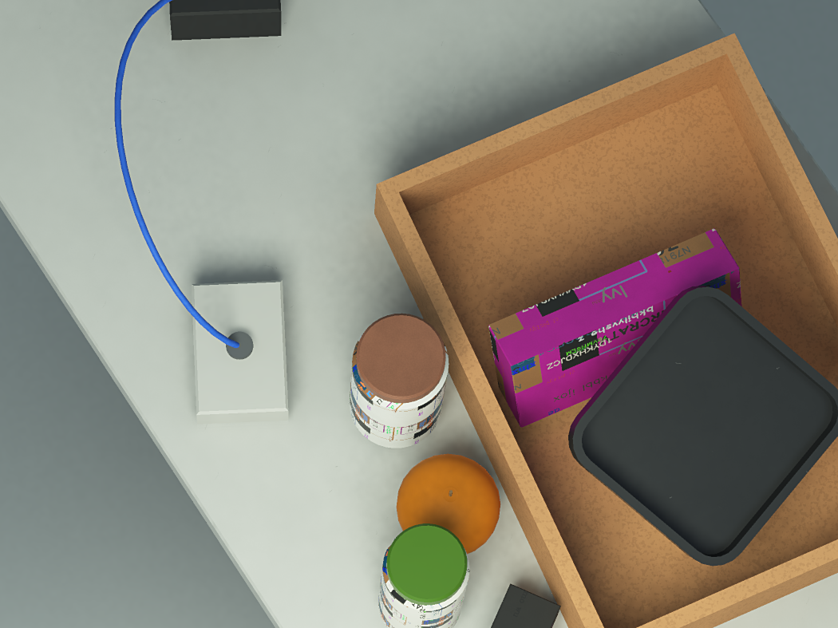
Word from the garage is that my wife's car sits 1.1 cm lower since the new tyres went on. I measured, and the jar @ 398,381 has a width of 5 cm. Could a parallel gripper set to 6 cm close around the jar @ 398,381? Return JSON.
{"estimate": true}
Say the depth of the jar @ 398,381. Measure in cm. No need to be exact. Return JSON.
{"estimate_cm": 200}
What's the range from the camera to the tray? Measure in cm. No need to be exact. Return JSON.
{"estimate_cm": 204}
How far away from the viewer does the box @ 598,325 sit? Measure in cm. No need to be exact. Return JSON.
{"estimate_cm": 205}
